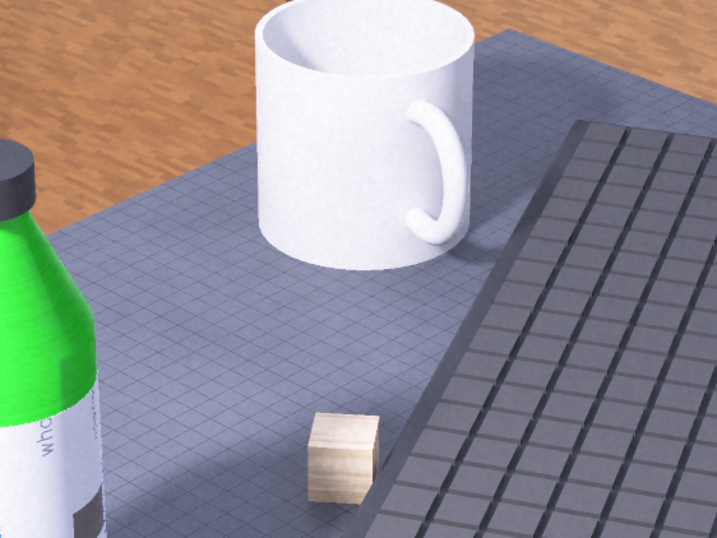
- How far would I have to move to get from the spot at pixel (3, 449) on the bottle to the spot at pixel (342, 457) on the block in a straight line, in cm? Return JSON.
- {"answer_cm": 17.7}
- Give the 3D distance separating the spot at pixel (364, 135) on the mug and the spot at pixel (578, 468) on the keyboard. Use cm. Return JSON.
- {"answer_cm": 19.6}
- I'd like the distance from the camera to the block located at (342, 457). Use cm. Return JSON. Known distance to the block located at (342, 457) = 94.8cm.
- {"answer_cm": 94.8}
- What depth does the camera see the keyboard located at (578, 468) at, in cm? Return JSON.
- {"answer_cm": 94.6}
